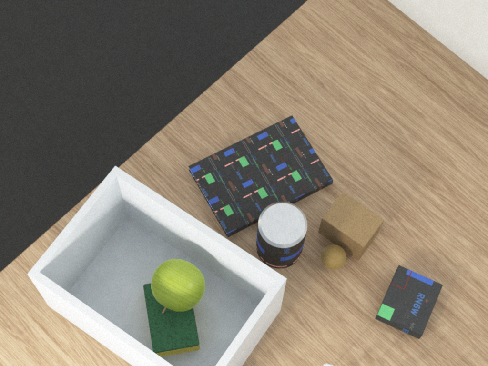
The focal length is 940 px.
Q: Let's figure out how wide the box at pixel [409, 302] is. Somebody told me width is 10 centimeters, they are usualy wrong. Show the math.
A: Distance ≈ 144.2 cm
Edges: (386, 292), (431, 311)
Span in pixels = √((431 − 386)² + (311 − 292)²) = 49 px
True span = distance × span in pixels / focal length = 144.2 × 49 / 940 = 7.5 cm
